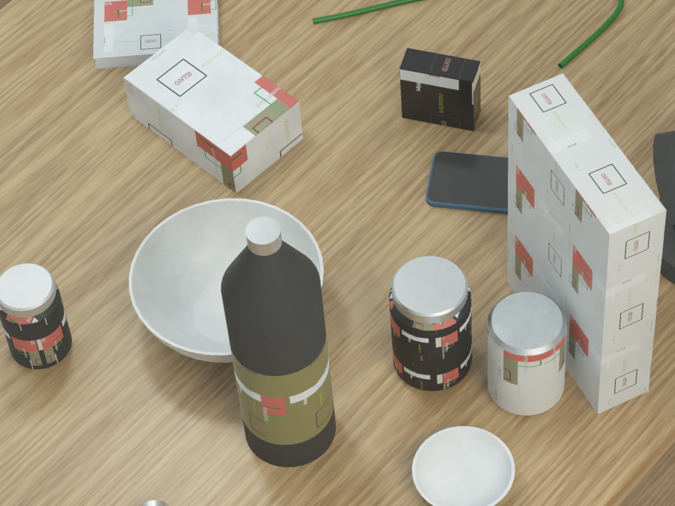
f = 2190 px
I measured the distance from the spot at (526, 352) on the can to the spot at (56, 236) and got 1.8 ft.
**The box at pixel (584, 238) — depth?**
6.4 ft.

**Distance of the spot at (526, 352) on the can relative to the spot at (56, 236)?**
1.8 ft.

